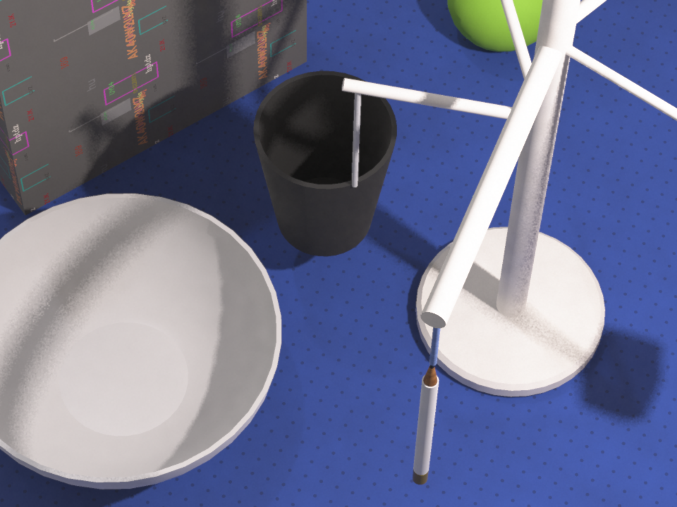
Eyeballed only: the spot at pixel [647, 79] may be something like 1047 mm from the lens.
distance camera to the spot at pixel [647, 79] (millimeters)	1451
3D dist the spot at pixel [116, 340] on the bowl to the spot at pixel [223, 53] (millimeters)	201
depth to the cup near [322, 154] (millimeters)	1331
